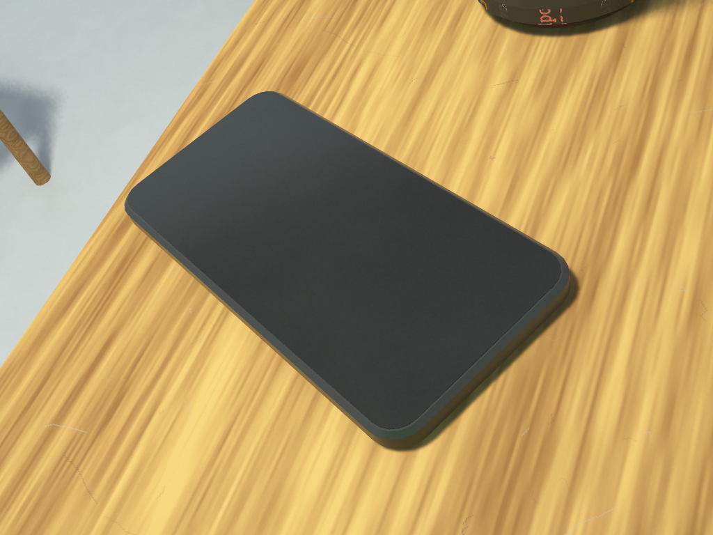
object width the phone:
2.8 inches
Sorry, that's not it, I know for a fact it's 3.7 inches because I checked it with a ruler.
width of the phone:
3.7 inches
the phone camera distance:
13 inches
